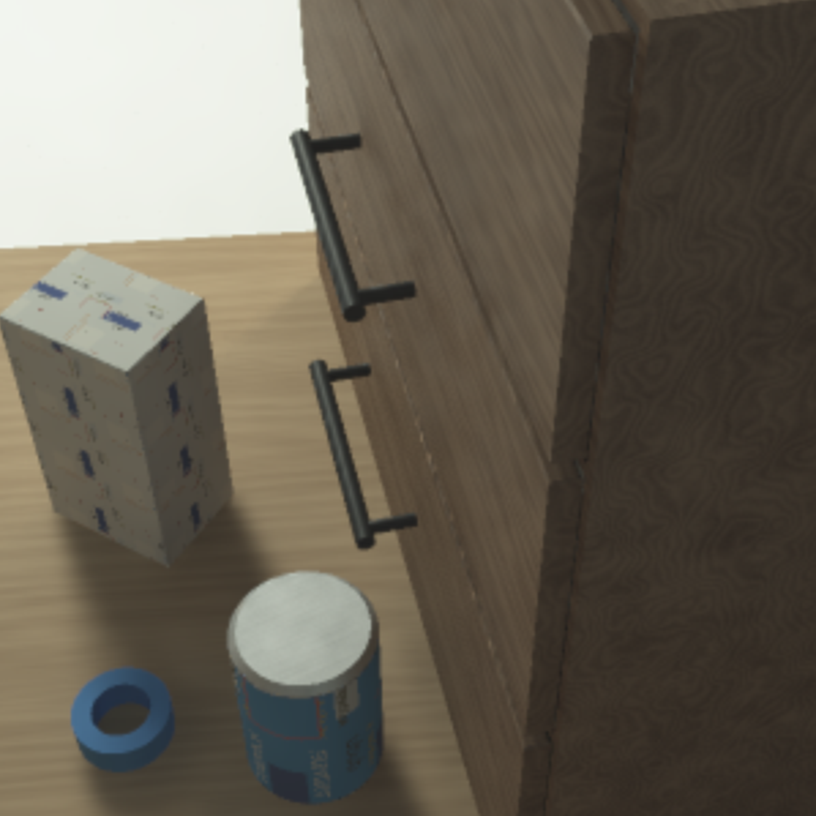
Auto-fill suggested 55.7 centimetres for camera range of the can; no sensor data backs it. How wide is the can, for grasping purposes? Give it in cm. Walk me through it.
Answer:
Depth ≈ 68.3 cm
Opposite edges: (236, 692), (380, 683)
Size in pixels = sqrt((380 - 236)^2 + (692 - 683)^2) = 144 px
Focal length ≈ 1410 px
Actual size = depth * size in pixels / focal length = 68.3 * 144 / 1410 = 7.0 cm
